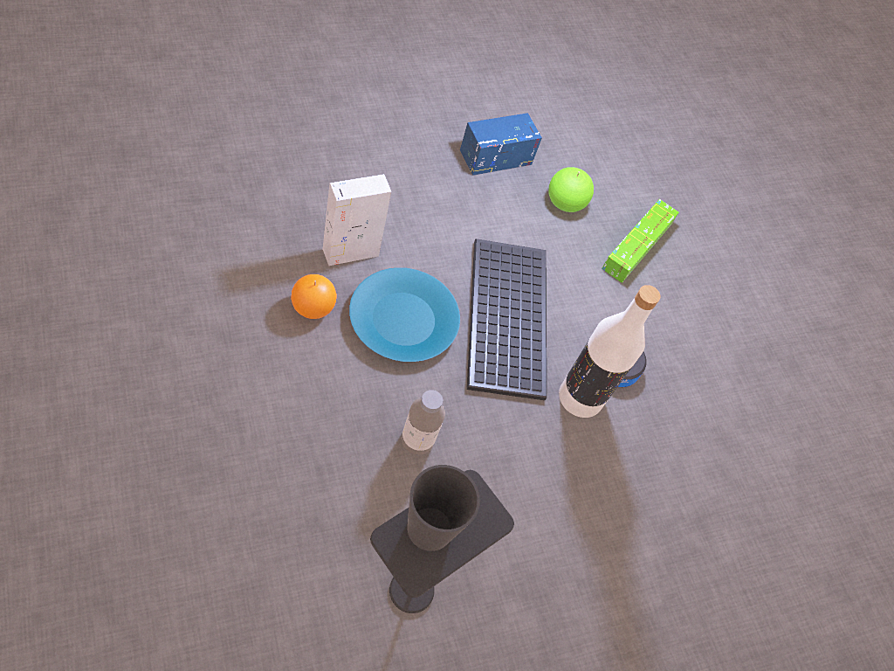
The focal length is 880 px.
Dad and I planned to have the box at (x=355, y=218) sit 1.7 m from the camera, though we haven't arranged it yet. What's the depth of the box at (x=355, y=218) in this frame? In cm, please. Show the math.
Physical size ~ 9.6 cm
Endpoints: (326, 216), (384, 223)
Size in pixels = sqrt((384 - 326)**2 + (223 - 216)**2) = 58 px
Distance from the camera = focal length * physical size / size in pixels = 880 * 9.6 / 58 = 145.7 cm
